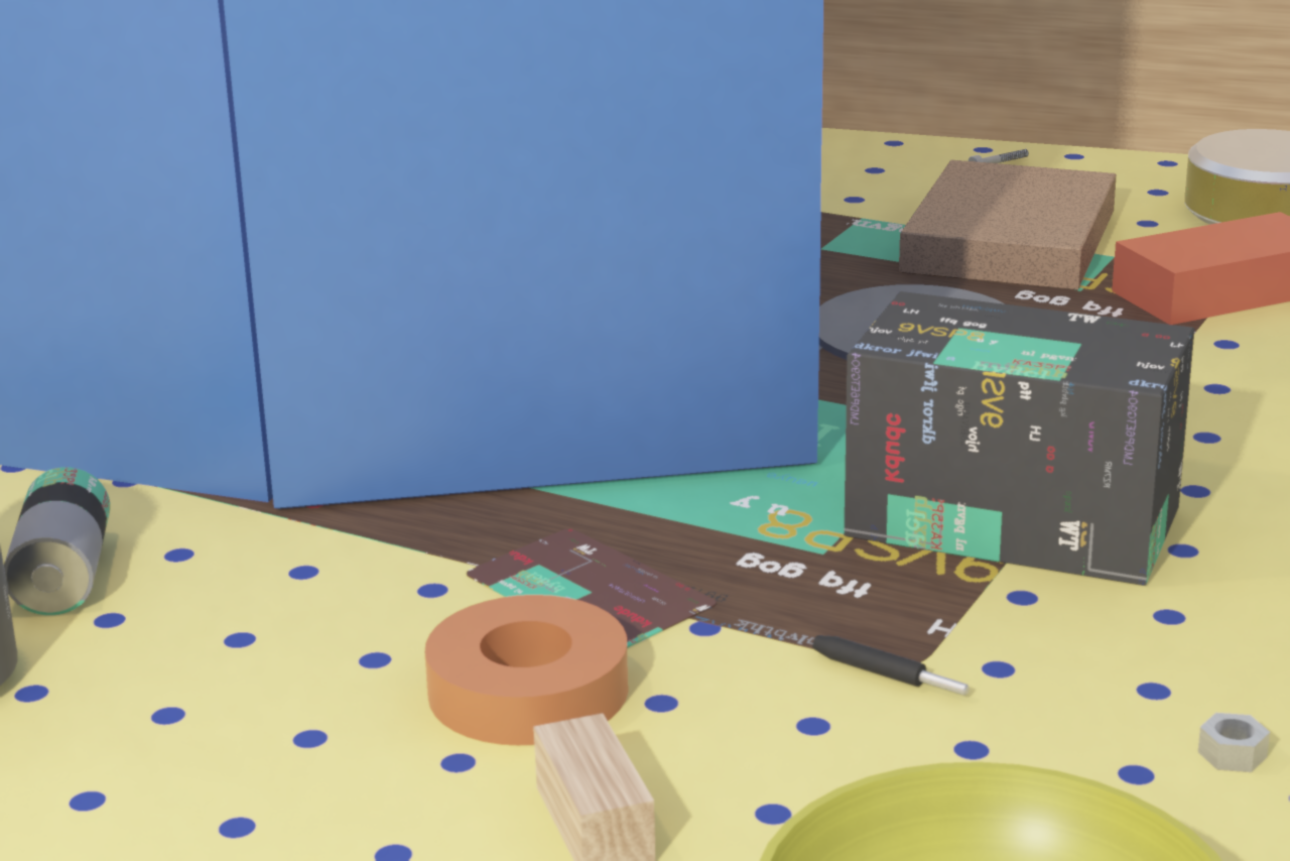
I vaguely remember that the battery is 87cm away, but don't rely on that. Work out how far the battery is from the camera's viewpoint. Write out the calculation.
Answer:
True size ~ 3.2 cm
Endpoints: (14, 531), (100, 551)
Apparent size = sqrt((100 - 14)**2 + (551 - 531)**2) = 88 px
Focal length ~ 2240 px
Distance = focal length * true size / apparent size = 2240 * 3.2 / 88 = 81.5 cm
